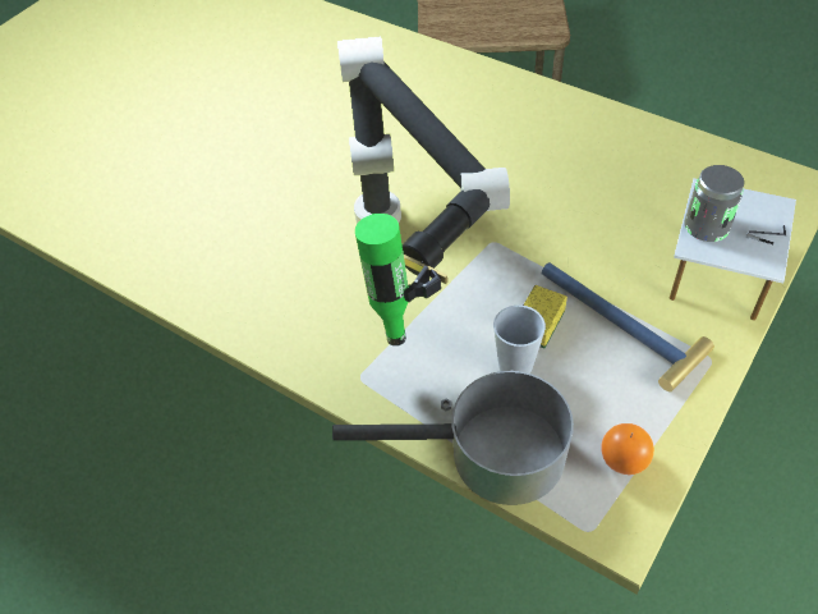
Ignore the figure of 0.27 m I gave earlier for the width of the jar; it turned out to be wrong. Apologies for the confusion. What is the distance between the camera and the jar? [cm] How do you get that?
Actual span ≈ 6.9 cm
Edge pixels: (691, 195), (736, 210)
Span in pixels = √((736 - 691)² + (210 - 195)²) = 47 px
Focal length ≈ 860 px
Depth = focal length × actual span / span in pixels = 860 × 6.9 / 47 = 126.3 cm
